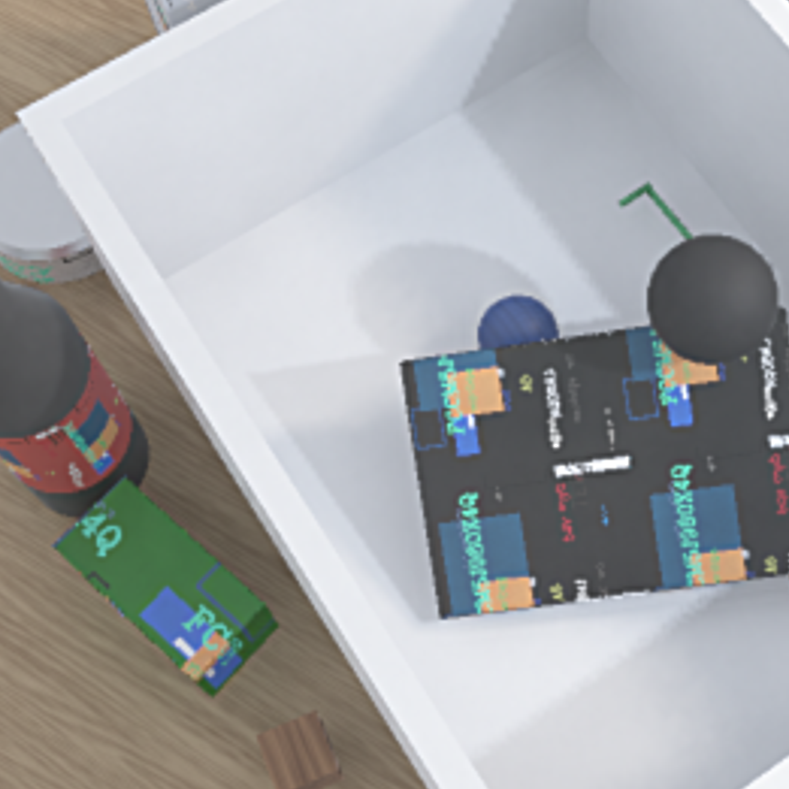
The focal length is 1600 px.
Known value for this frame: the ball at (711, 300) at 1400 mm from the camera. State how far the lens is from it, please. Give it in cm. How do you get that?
Distance from the camera = 140.0 cm (your figure)
There's nothing to calculate: the depth is 140.0 cm.
